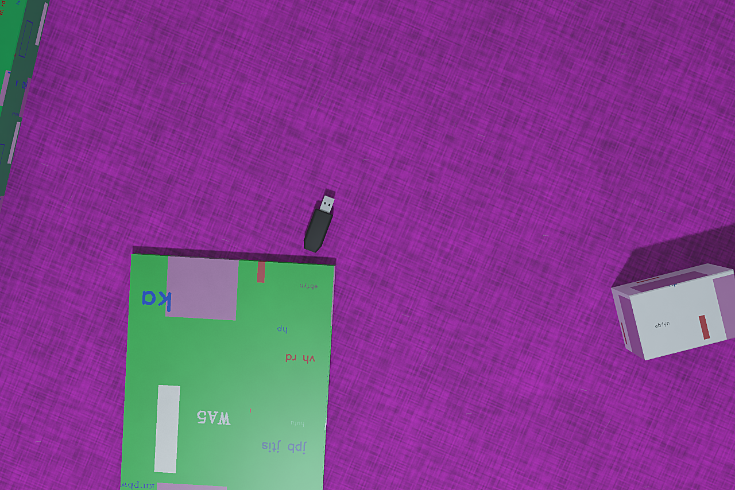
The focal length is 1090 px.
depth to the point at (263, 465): 0.84 m
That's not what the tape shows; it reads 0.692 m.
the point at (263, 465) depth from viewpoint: 0.692 m
